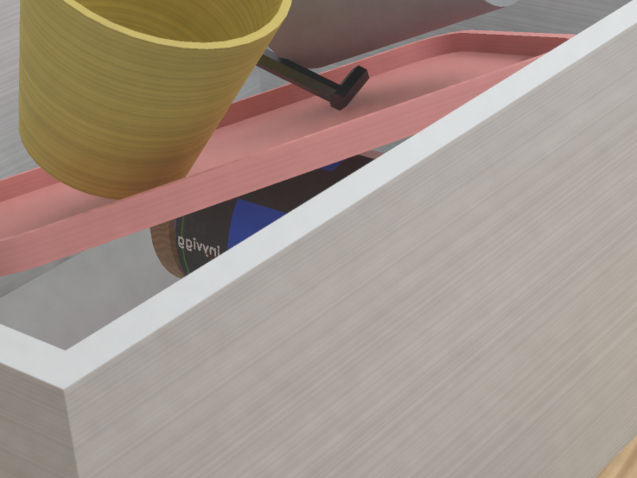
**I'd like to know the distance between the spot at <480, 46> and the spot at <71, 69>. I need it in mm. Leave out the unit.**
215

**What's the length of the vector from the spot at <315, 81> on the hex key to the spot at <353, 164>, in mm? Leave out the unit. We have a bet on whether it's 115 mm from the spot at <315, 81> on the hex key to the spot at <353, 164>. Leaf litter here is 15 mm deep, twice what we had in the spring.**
38

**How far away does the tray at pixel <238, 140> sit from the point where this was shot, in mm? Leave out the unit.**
615

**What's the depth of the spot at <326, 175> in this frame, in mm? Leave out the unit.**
625

